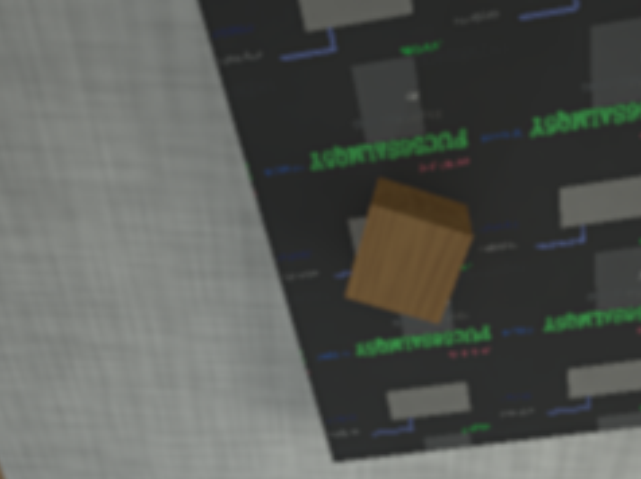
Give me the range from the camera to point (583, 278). ~233 mm
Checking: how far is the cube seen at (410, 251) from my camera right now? ~205 mm
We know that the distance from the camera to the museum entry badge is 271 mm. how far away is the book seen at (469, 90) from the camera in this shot ~218 mm
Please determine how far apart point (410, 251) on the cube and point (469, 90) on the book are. ~62 mm
